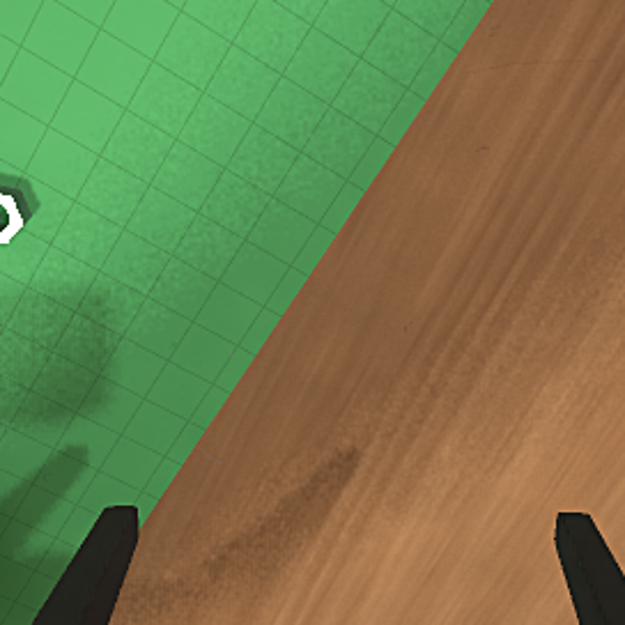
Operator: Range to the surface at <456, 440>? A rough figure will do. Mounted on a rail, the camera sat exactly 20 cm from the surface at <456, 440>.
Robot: 20 cm
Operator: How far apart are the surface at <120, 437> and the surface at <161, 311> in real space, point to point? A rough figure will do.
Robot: ~4 cm
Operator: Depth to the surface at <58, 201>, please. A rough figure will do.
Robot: ~18 cm
